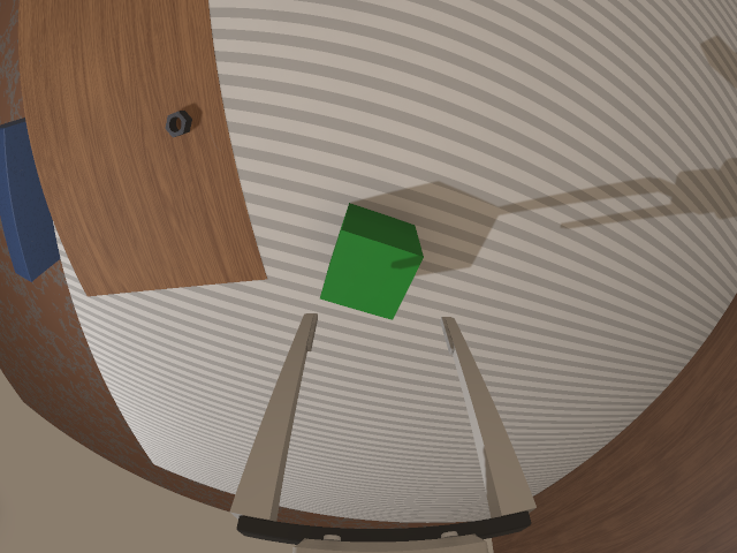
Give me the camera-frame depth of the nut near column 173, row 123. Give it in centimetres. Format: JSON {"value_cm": 19.5}
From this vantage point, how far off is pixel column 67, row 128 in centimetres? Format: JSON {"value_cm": 18.6}
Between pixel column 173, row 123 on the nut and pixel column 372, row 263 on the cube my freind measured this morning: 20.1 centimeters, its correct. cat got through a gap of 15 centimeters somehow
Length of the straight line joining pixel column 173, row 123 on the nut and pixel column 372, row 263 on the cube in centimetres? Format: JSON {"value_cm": 20.1}
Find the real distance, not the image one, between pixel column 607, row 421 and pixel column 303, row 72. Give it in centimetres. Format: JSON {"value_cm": 70.6}
